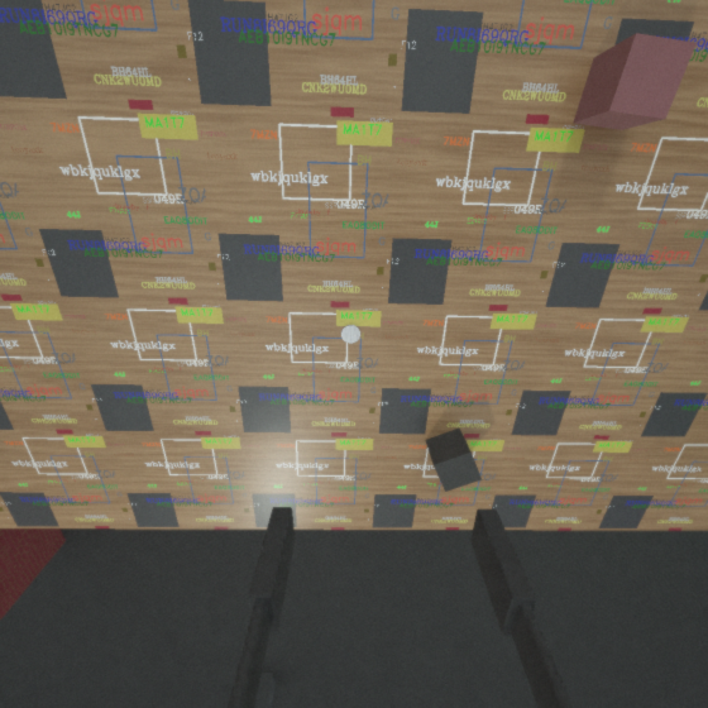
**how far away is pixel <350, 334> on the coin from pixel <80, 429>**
0.344 m.

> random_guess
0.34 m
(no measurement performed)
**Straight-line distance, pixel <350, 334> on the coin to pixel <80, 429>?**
0.344 m.

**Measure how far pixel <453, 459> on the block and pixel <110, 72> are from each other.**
0.466 m.

